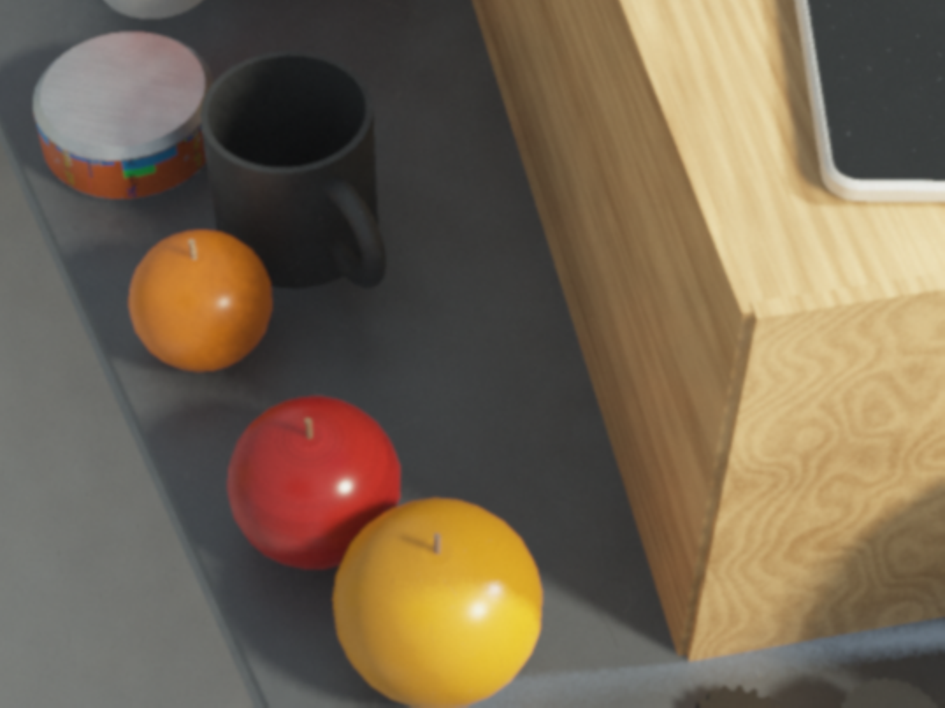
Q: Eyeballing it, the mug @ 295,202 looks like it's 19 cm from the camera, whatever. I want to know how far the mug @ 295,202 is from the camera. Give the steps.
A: Actual size ≈ 10.5 cm
Endpoints: (281, 51), (301, 288)
Size in the image = √((301 − 281)² + (288 − 51)²) = 238 px
Focal length ≈ 1870 px
Distance from the camera = focal length × actual size / size in the image = 1870 × 10.5 / 238 = 82.5 cm
